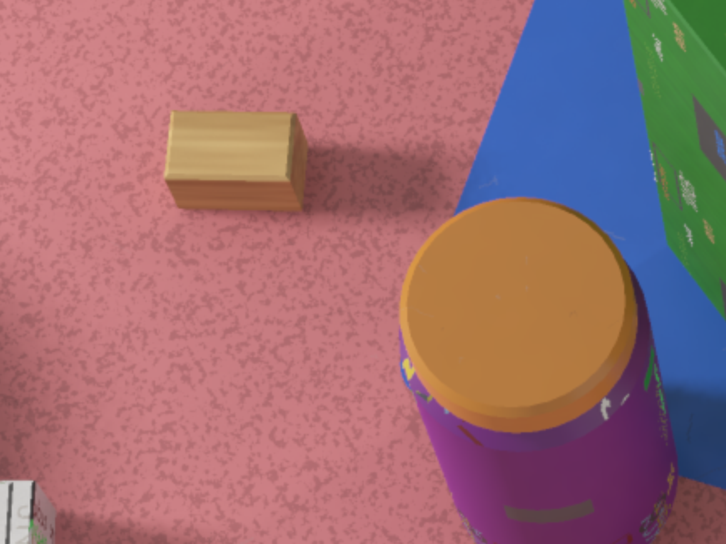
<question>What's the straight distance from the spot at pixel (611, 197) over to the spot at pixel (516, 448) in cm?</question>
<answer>roughly 16.4 cm</answer>
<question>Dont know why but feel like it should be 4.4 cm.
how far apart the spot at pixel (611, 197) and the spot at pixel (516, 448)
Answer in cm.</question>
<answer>roughly 16.4 cm</answer>
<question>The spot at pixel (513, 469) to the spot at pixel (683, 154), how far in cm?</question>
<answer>roughly 9.3 cm</answer>
